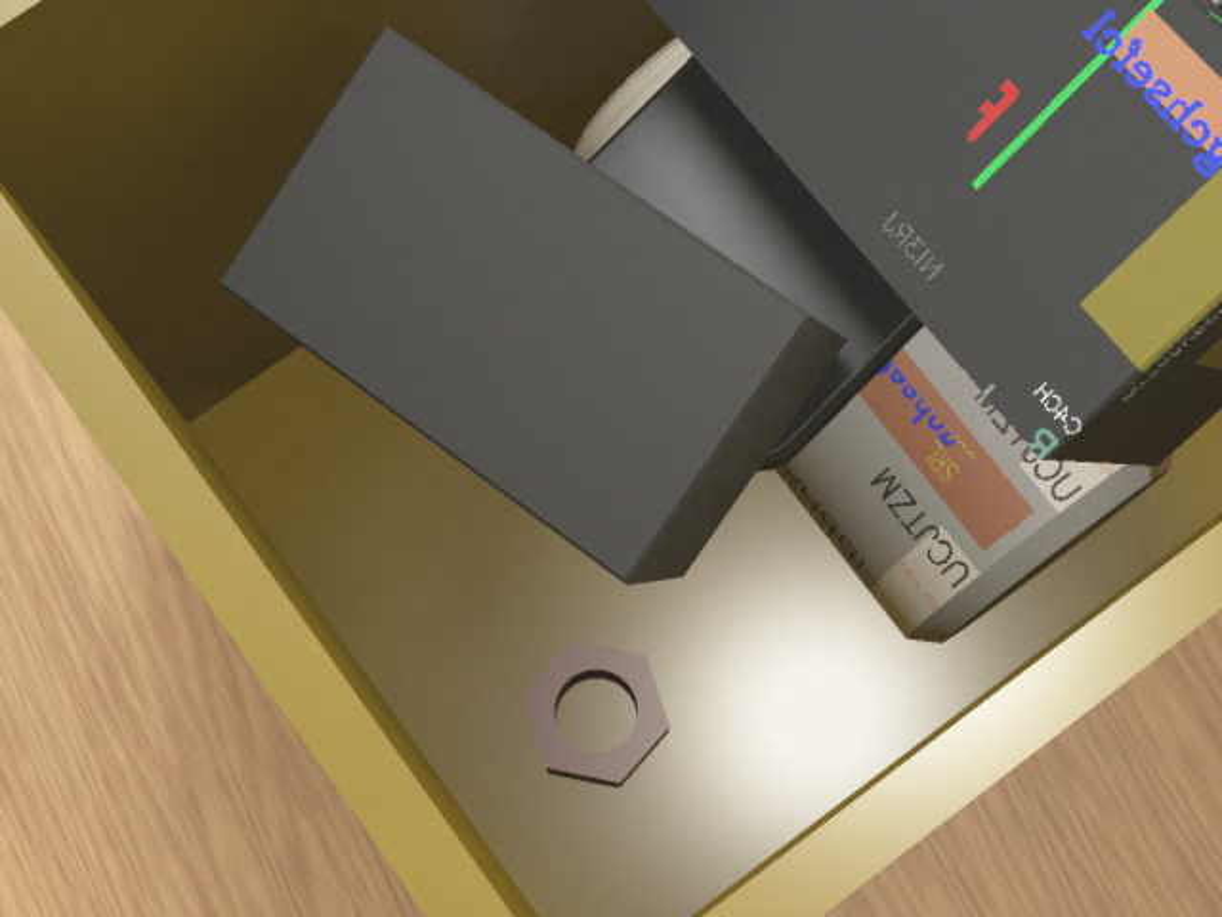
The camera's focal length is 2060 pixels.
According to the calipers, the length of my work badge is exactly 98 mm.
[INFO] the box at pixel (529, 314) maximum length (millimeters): 101
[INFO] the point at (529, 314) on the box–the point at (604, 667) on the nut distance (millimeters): 169
